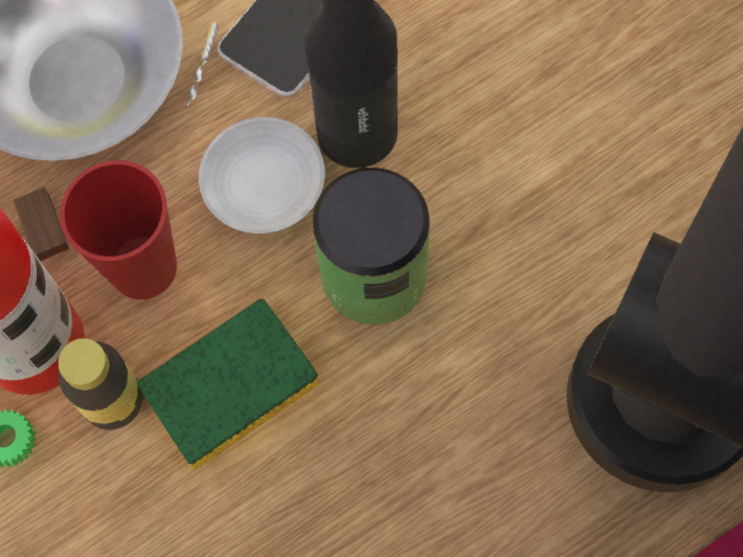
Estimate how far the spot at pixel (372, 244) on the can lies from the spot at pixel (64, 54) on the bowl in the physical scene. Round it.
13 inches
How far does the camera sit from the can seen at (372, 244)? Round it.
33 inches
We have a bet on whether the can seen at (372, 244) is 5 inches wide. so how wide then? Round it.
3 inches
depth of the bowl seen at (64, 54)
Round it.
41 inches
